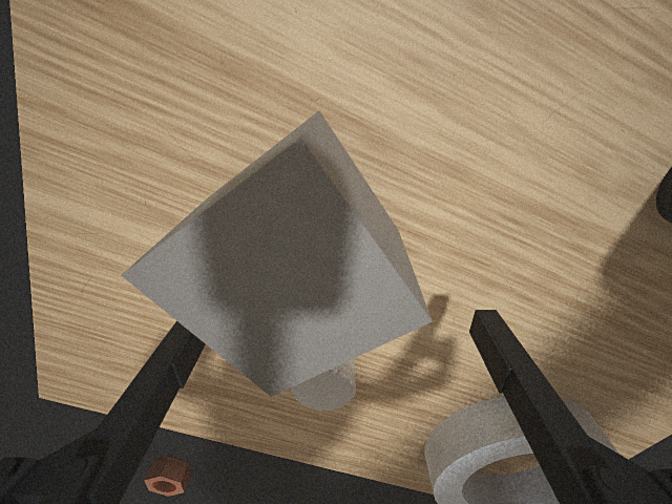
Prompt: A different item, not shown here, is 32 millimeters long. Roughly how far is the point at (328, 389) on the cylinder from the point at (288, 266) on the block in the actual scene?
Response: About 100 millimeters.

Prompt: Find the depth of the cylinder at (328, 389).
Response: About 151 millimeters.

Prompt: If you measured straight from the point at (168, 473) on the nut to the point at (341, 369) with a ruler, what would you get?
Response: About 173 millimeters.

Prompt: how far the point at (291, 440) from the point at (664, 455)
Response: About 261 millimeters.

